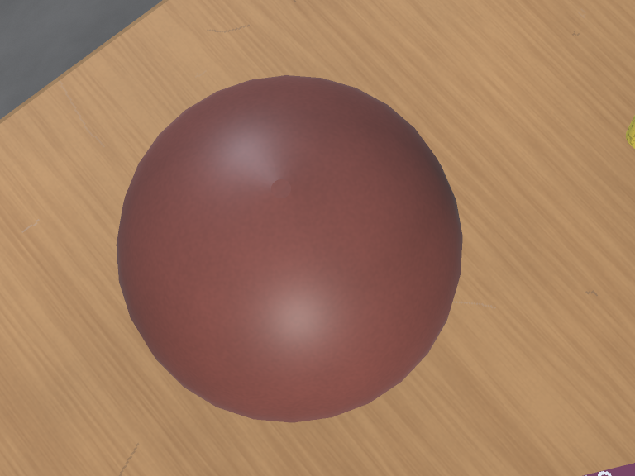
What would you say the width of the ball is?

64 millimetres, roughly.

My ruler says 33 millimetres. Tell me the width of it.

From what you told me, 33 millimetres.

